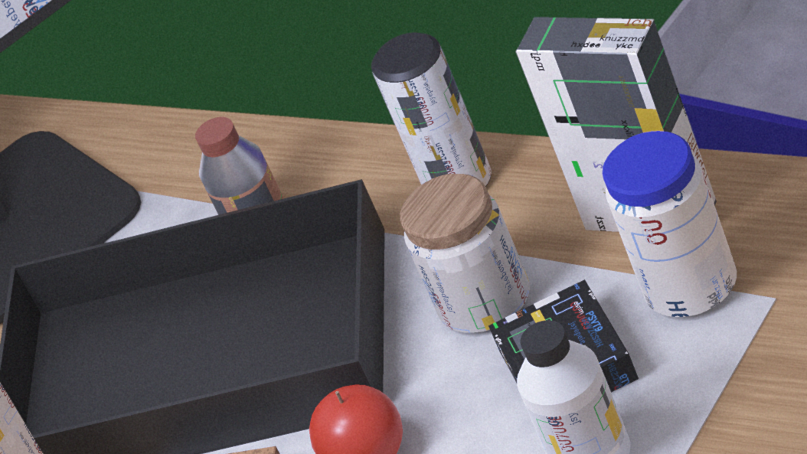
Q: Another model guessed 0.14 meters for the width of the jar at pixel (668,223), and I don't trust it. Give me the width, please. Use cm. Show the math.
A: Depth ≈ 201.7 cm
Endpoints: (622, 240), (714, 208)
Apparent span = √((714 − 622)² + (240 − 208)²) = 97 px
Focal length ≈ 2960 px
Real span = depth × apparent span ÷ focal length = 201.7 × 97 ÷ 2960 = 6.6 cm
